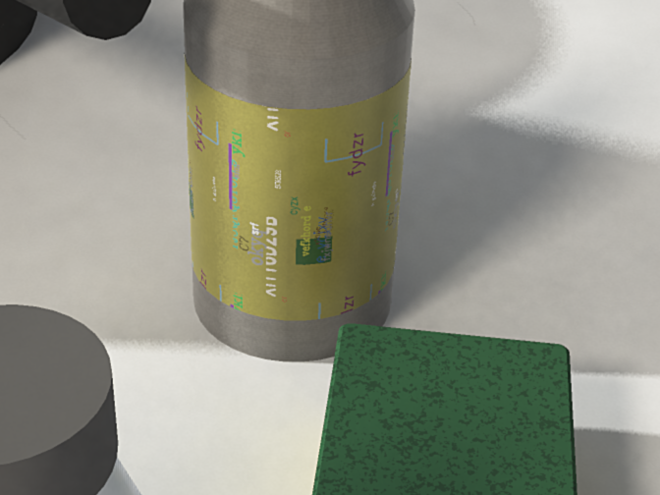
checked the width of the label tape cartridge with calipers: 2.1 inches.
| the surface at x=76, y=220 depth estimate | 16.3 inches |
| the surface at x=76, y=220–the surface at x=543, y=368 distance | 6.6 inches |
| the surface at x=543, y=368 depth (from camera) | 12.4 inches |
